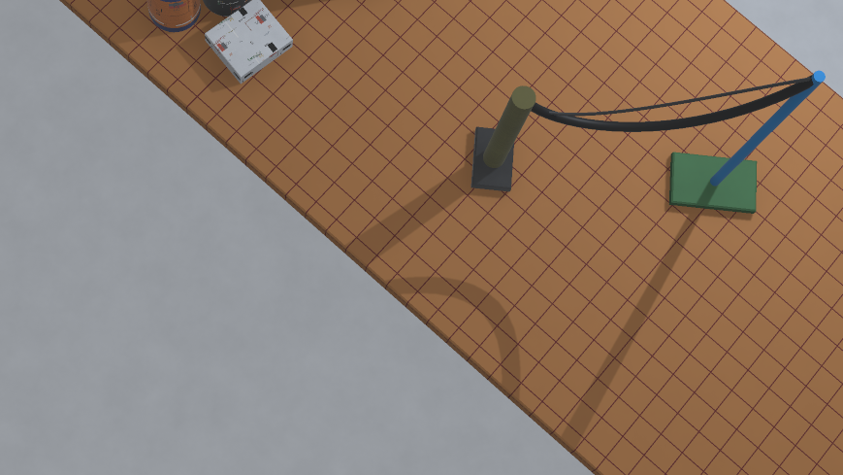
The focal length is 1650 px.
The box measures 0.09 metres across.
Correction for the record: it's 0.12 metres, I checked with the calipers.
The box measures 0.12 metres across.
